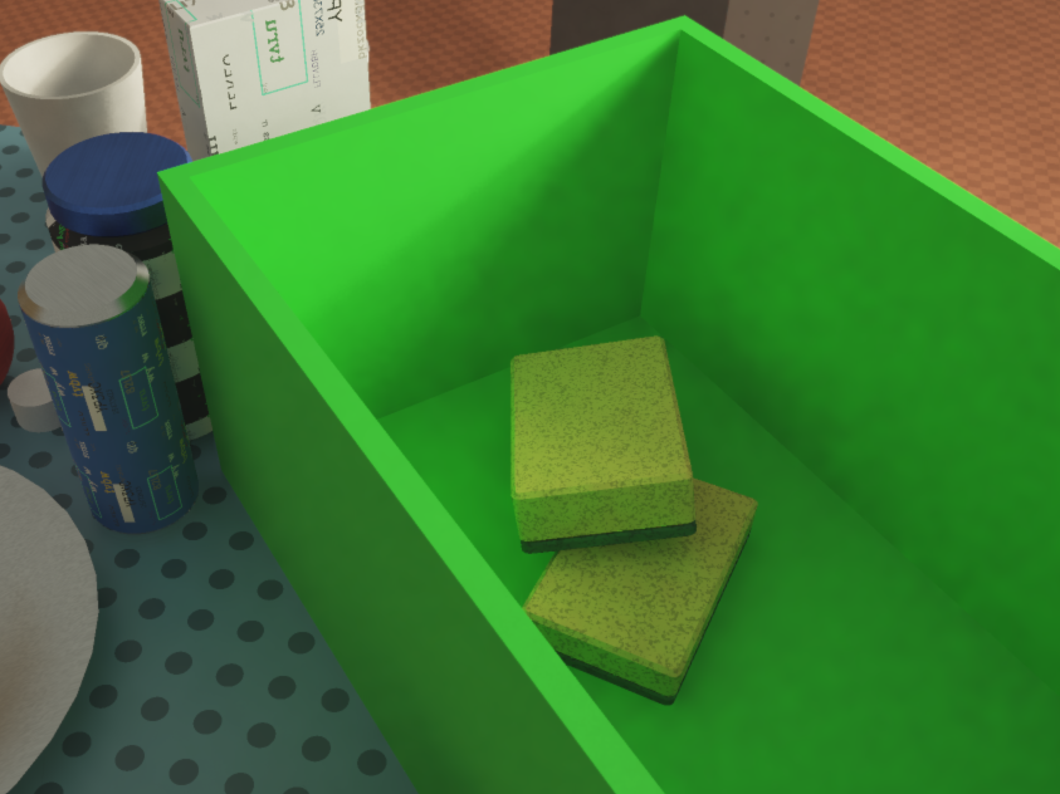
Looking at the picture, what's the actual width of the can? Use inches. 2 inches
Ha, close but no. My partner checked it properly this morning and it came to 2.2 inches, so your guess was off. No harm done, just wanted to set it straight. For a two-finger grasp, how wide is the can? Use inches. 2.2 inches
